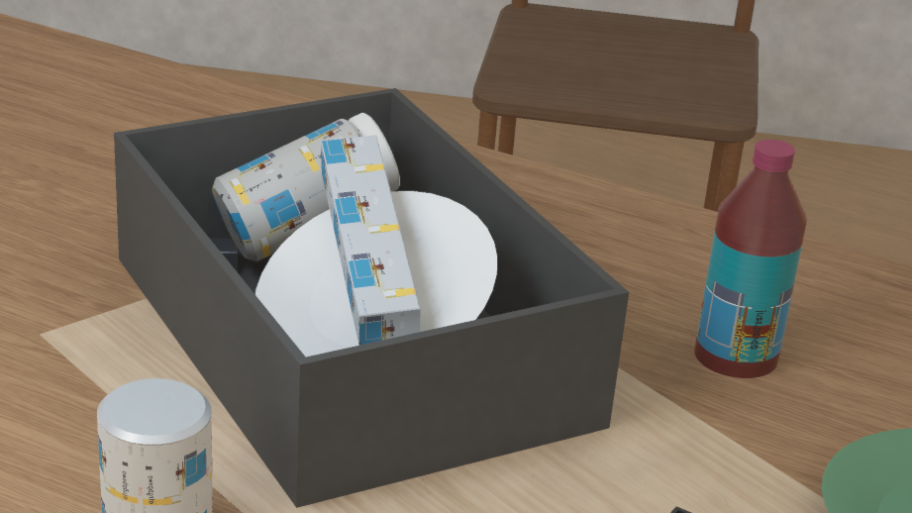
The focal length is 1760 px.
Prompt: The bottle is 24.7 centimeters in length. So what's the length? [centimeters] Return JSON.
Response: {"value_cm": 24.7}

